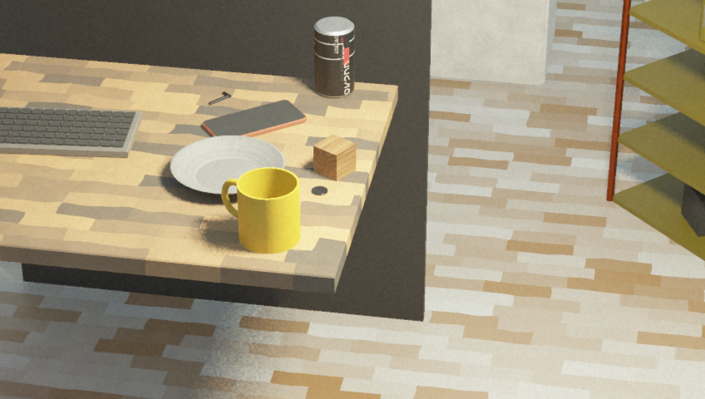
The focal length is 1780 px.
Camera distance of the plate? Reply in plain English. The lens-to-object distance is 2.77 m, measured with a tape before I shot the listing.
No need to estimate: it's 2.77 m.
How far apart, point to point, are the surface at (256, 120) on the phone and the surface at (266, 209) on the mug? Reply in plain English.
0.39 m
